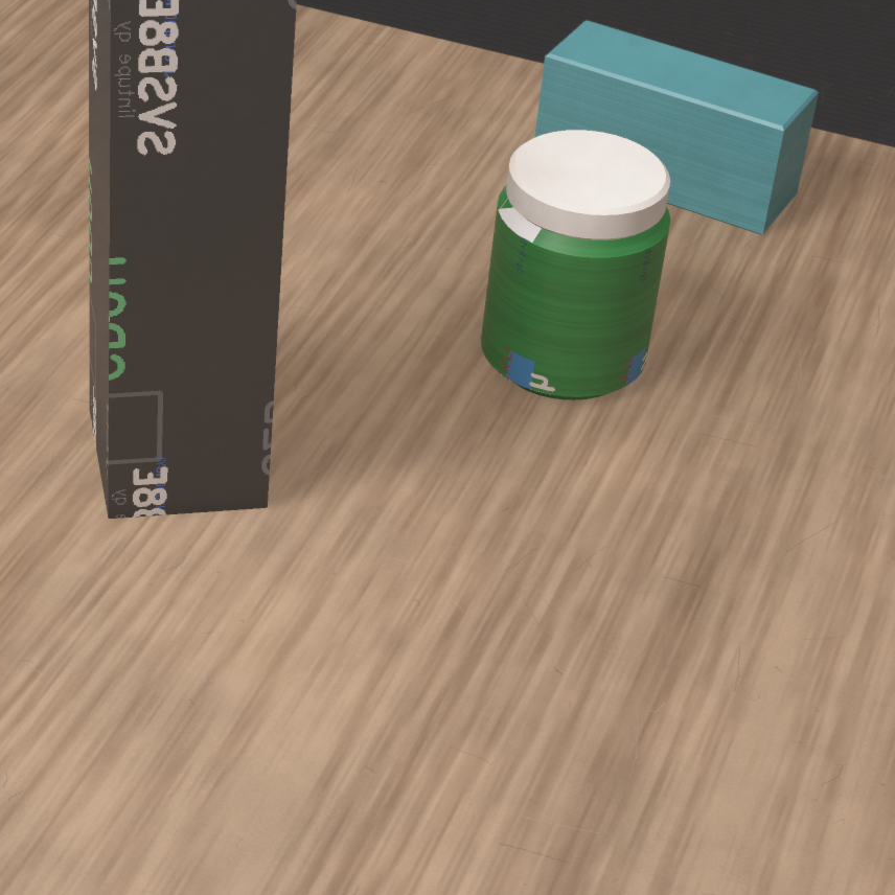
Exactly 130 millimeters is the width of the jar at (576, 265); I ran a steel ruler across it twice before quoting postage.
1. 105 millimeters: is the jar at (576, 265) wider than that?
yep
